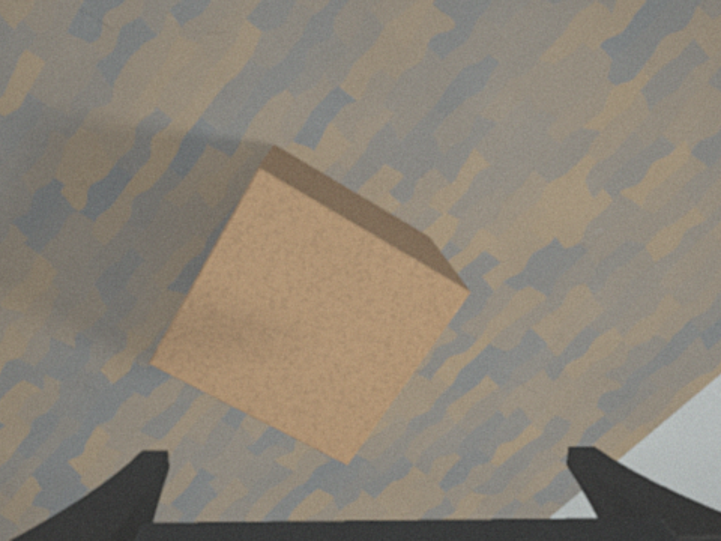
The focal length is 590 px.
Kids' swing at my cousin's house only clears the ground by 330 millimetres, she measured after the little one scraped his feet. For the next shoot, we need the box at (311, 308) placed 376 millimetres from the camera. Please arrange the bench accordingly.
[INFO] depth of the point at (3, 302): 280 millimetres
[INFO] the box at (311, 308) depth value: 207 millimetres
